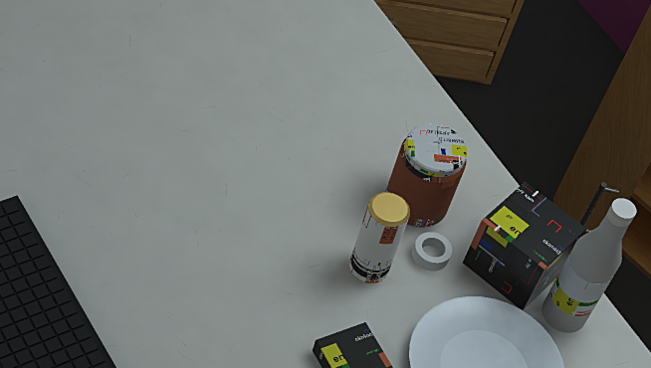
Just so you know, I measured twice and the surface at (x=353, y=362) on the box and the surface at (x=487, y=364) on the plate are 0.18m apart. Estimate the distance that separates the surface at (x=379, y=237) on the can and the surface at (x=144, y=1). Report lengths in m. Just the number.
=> 0.58
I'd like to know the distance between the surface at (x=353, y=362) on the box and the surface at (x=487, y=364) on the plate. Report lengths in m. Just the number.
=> 0.18
